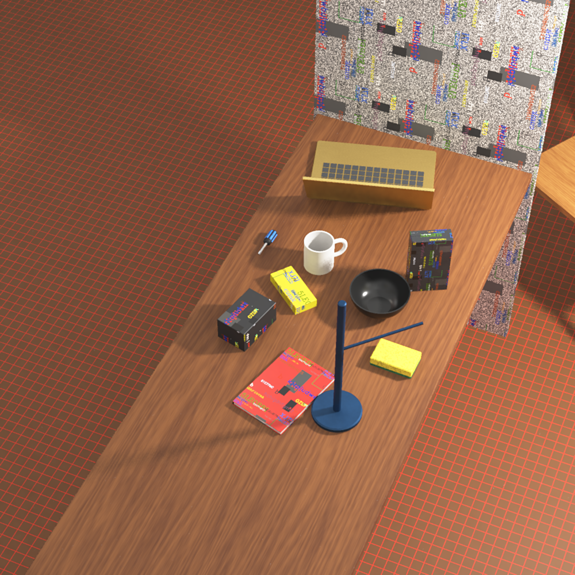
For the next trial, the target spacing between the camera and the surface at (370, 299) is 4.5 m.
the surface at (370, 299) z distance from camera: 3.27 m.
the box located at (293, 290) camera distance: 3.27 m.
